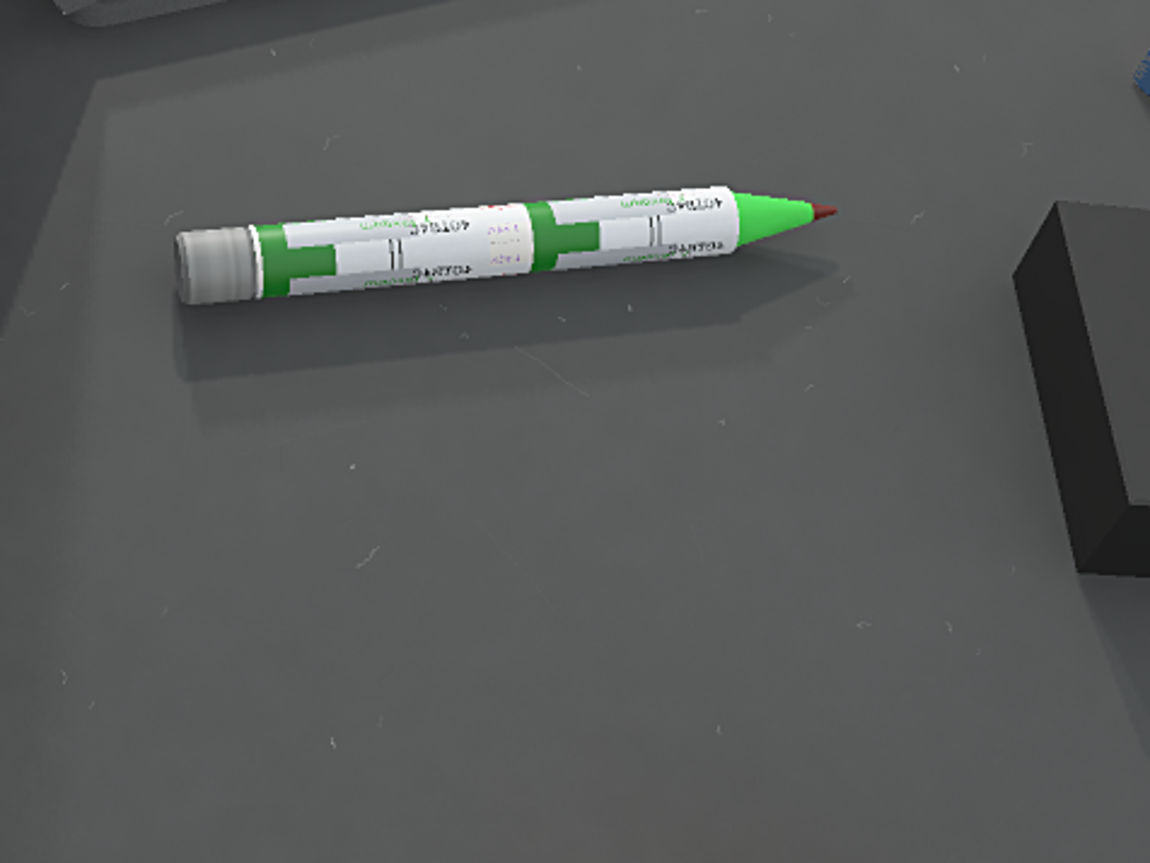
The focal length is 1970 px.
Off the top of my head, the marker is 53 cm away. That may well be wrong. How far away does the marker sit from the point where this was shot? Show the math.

Actual size ≈ 1.4 cm
Endpoints: (503, 207), (509, 275)
Apparent size = √((509 − 503)² + (275 − 207)²) = 68 px
Distance from the camera = focal length × actual size / apparent size = 1970 × 1.4 / 68 = 40.6 cm
